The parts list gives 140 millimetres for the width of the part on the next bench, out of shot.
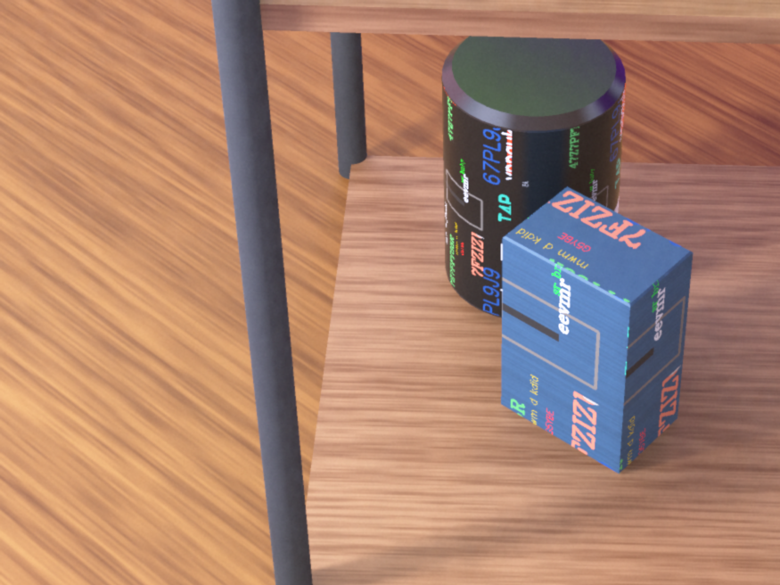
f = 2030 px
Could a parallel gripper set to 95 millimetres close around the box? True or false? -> True
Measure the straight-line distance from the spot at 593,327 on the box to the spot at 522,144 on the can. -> Approx. 84 millimetres
